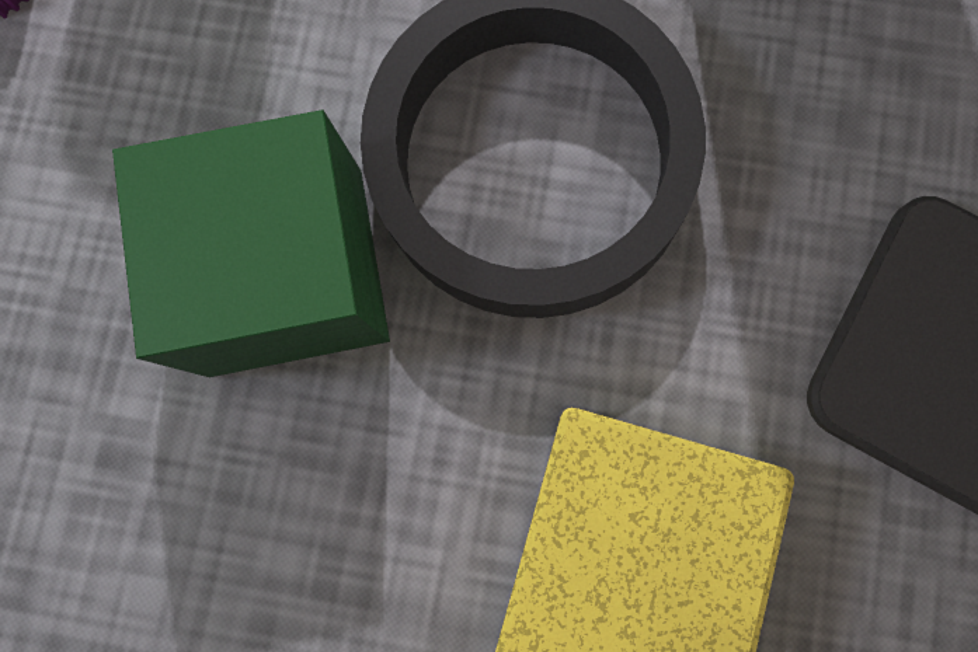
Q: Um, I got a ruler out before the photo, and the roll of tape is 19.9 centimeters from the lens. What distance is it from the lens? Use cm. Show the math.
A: Distance = 19.9 cm (your figure)
Answer: 19.9 cm
